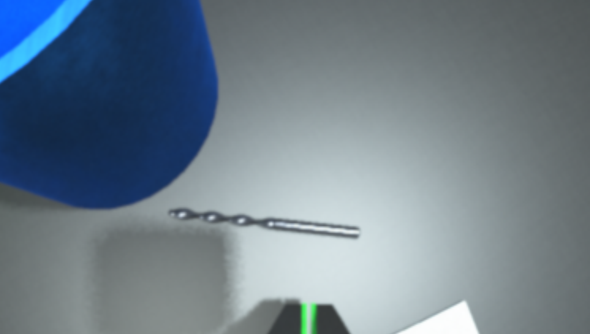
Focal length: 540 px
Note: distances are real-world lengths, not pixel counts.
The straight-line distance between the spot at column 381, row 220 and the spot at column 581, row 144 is 80 millimeters.
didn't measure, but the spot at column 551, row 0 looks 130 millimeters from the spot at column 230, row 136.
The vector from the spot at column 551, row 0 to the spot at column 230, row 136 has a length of 132 millimeters.
